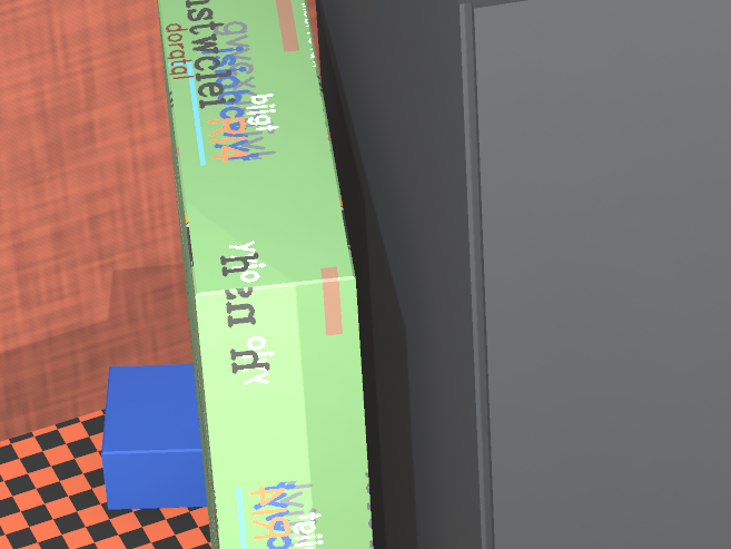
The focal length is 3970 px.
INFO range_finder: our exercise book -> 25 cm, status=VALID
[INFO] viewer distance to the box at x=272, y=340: 131.7 cm
